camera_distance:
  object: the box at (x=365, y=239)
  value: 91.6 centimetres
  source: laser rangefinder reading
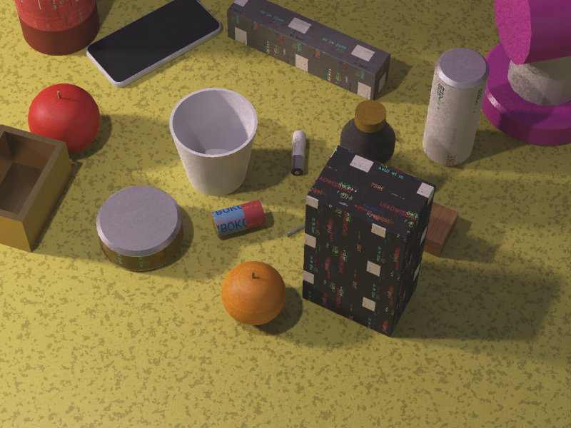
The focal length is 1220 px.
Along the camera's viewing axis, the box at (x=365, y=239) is 91.6 centimetres out.
